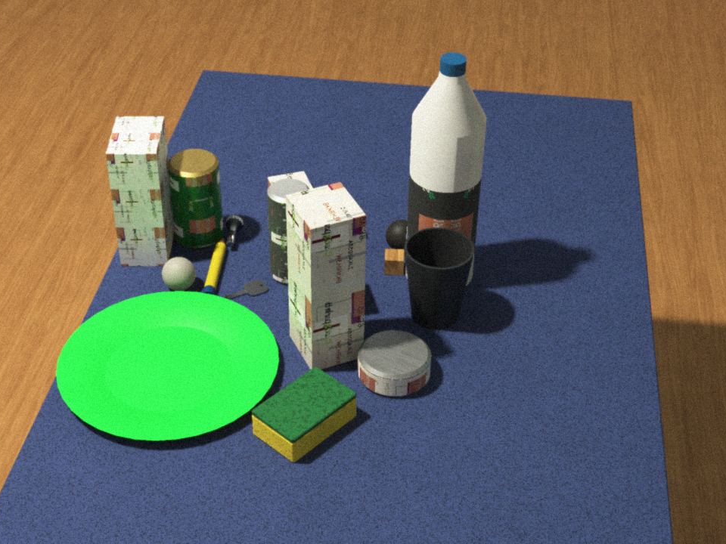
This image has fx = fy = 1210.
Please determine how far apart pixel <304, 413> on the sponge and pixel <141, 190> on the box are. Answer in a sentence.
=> I'd say 38 cm.
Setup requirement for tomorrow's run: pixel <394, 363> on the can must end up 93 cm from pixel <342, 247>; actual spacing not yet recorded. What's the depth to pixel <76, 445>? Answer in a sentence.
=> Pixel <76, 445> sits about 132 cm away.
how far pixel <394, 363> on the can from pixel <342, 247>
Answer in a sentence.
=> My estimate is 16 cm.
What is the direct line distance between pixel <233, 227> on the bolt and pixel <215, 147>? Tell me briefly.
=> Roughly 23 cm in a straight line.
